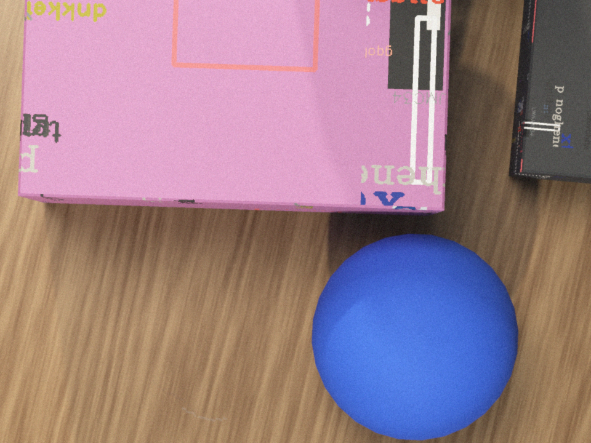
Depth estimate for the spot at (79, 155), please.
Roughly 689 mm
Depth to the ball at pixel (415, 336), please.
Roughly 698 mm
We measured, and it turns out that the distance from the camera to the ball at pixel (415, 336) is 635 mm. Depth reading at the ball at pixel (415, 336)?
635 mm
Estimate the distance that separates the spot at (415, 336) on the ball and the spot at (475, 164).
Roughly 83 mm
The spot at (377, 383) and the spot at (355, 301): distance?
Roughly 24 mm
